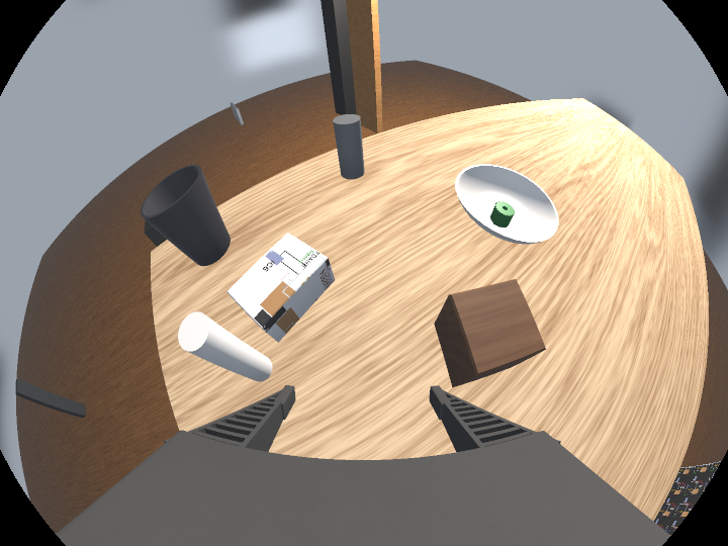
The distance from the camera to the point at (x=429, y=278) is 211mm.
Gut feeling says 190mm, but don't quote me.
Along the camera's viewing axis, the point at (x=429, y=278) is 211mm out.
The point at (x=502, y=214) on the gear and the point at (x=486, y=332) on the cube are 146mm apart.
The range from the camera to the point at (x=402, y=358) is 176mm.
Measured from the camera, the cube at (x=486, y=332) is 130mm away.
